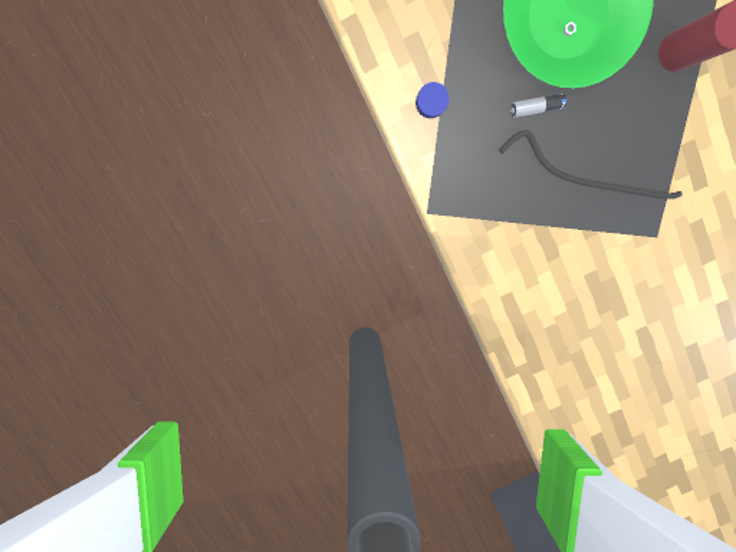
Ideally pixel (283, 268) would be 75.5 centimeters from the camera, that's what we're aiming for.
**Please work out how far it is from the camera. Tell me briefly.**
Looks like 106.1 centimeters.

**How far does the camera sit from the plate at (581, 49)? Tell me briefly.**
Looks like 37.6 centimeters.

